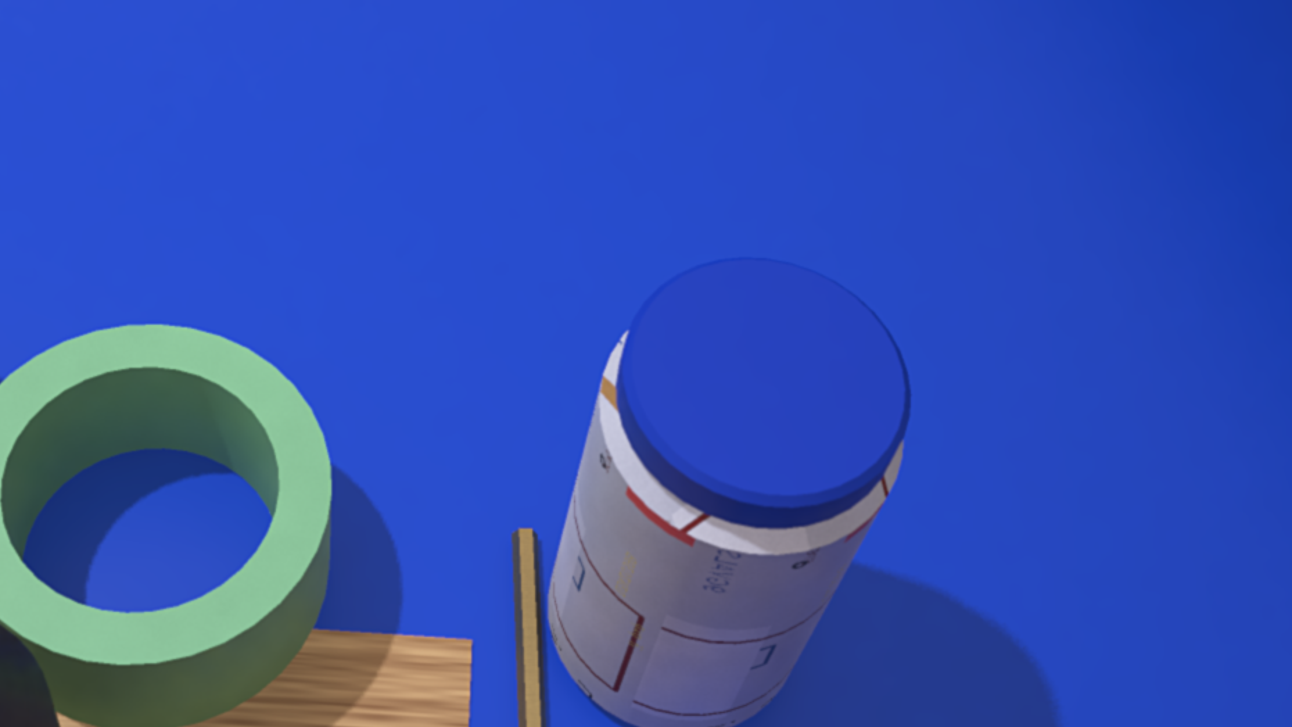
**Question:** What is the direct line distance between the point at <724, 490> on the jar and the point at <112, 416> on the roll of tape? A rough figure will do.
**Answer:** About 21 cm

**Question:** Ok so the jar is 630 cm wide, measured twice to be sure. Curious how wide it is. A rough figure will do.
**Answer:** 630 cm can't be right. It looks like about 7 cm.

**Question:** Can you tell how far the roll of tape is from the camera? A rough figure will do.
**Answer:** About 56 cm

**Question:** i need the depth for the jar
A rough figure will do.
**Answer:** About 42 cm

